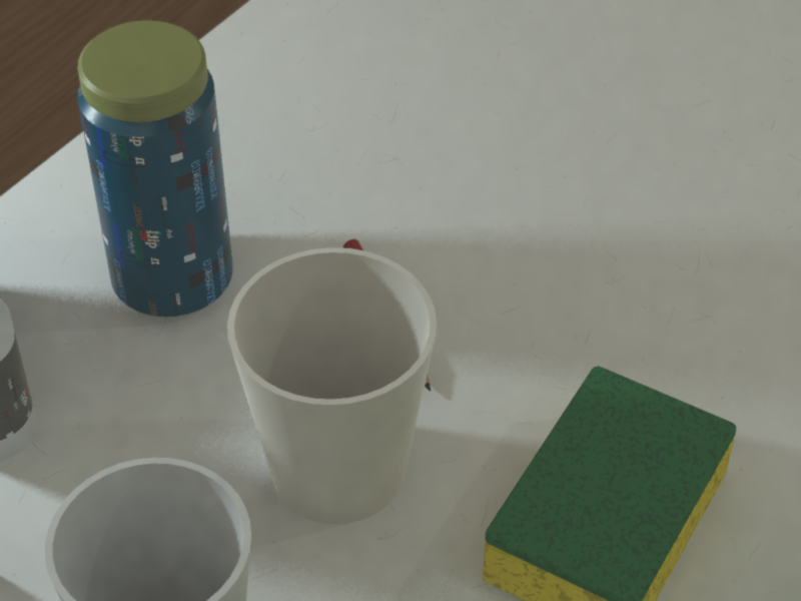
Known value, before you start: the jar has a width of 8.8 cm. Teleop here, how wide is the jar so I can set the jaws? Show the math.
Real size = 8.8 cm (your figure)
Answer: 8.8 cm
